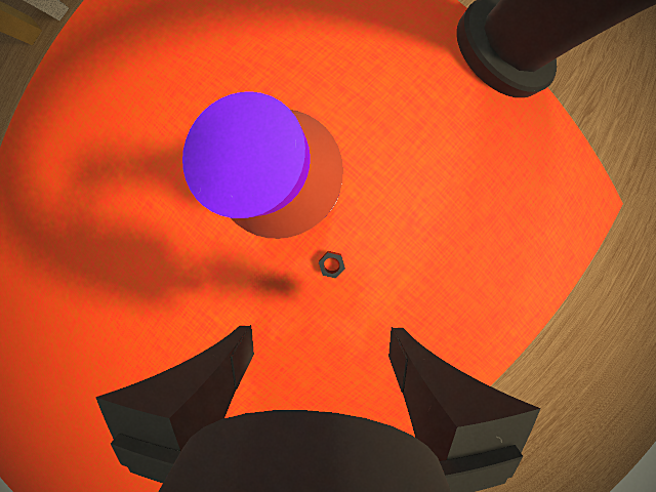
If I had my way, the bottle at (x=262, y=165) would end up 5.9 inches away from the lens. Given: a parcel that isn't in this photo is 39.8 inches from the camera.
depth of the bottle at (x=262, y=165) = 2.5 inches.
